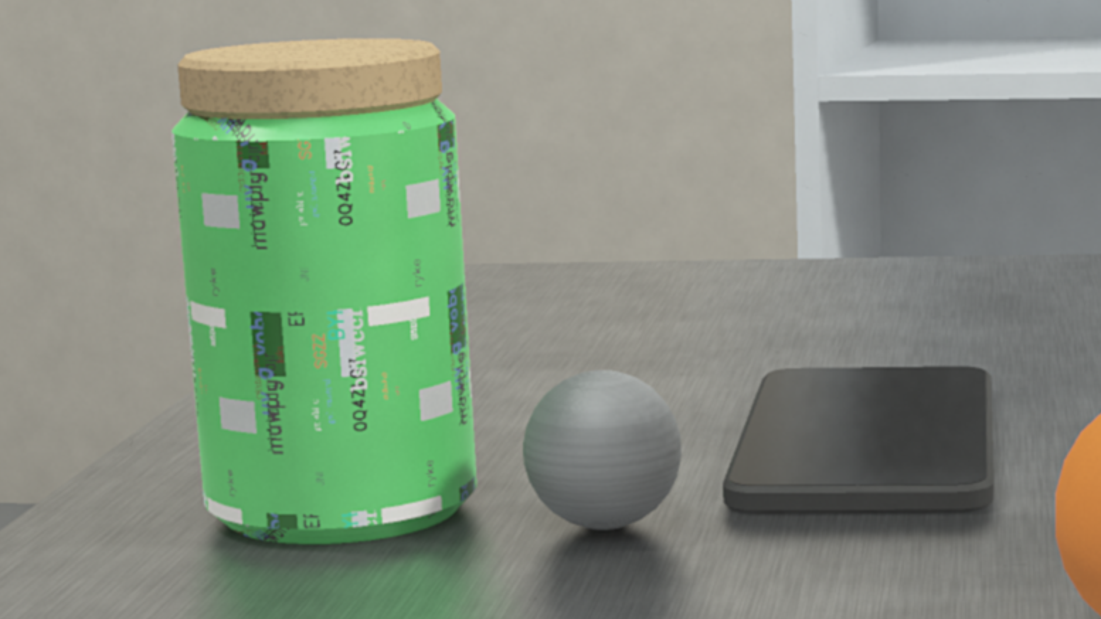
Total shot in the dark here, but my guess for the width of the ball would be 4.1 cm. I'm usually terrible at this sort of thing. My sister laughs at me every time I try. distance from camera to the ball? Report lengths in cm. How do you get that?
Real span ≈ 4.3 cm
Edge pixels: (546, 505), (658, 394)
Span in the image = √((658 − 546)² + (505 − 394)²) = 158 px
Focal length ≈ 2520 px
Depth = focal length × real span ÷ span in the image = 2520 × 4.3 ÷ 158 = 68.6 cm
